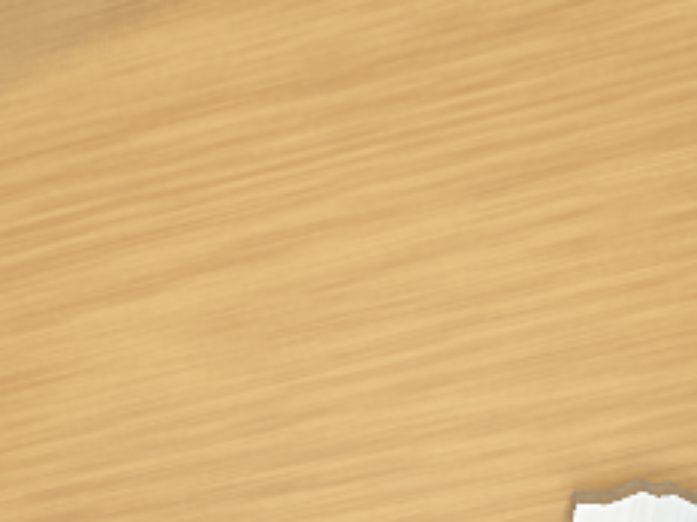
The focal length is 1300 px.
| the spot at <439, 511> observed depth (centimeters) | 13.3 |
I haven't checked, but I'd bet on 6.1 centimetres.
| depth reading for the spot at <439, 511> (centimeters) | 13.3 |
